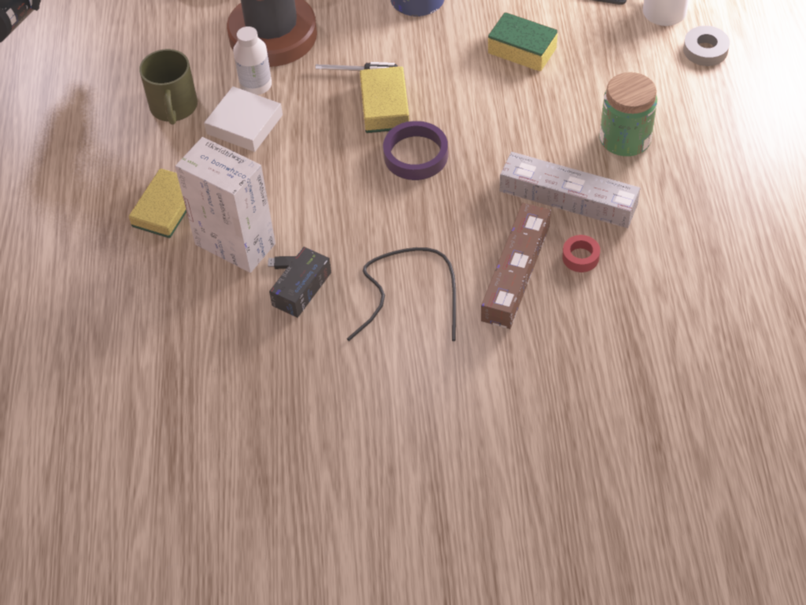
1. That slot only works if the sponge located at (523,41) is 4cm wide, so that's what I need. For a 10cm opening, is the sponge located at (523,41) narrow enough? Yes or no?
Yes
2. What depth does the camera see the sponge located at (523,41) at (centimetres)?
217
